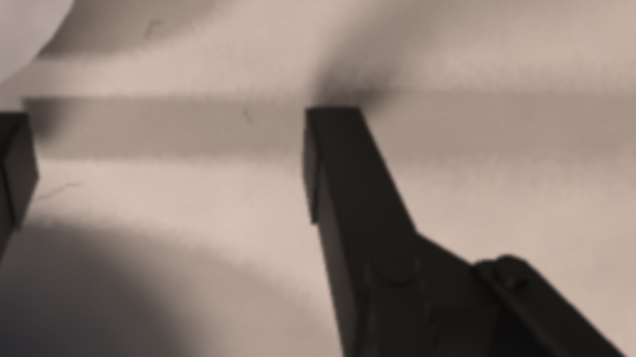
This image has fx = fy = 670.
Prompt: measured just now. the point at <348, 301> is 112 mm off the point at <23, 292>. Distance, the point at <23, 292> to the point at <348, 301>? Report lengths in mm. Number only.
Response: 112

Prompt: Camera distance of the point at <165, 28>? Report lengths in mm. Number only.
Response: 138

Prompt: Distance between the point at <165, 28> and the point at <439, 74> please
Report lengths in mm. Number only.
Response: 64

